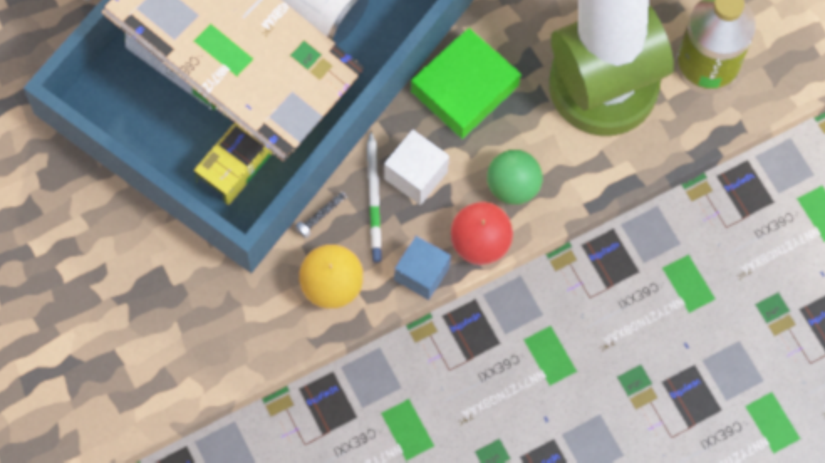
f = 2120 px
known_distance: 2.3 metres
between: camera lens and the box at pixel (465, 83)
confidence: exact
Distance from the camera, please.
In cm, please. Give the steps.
Depth: about 230.0 cm (given)
No estimate is needed, so the answer is 230.0 cm.
